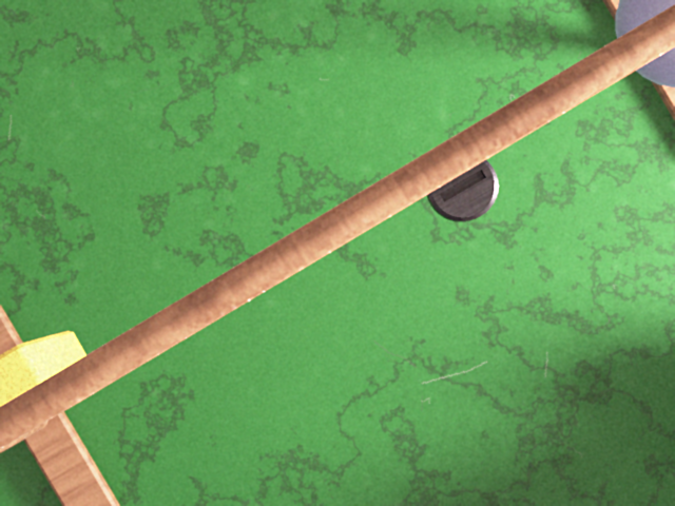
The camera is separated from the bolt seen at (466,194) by 551mm.
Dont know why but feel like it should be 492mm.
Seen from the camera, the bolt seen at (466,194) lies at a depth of 551mm.
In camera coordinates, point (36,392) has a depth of 511mm.
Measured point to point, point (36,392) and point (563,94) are 240mm apart.
